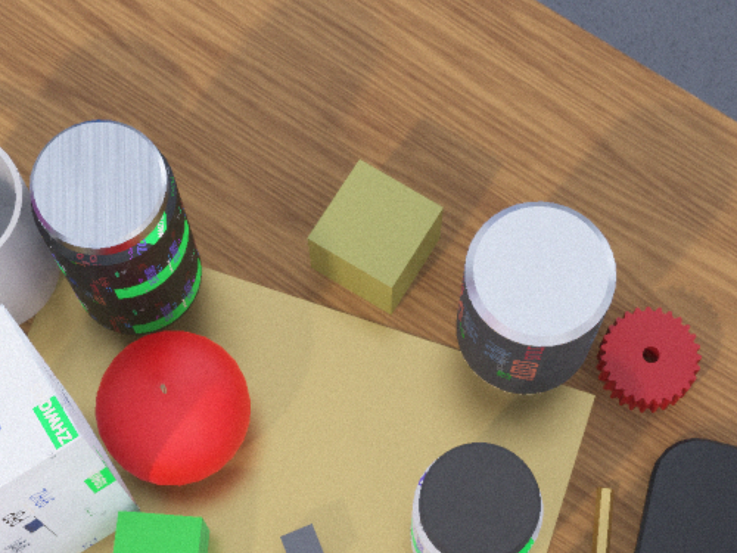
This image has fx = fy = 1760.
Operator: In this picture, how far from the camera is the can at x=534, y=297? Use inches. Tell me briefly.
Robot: The can at x=534, y=297 sits 33.5 inches from the camera.
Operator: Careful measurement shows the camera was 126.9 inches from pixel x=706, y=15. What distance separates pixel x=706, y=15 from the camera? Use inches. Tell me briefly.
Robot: The distance from the camera to pixel x=706, y=15 is 126.9 inches.
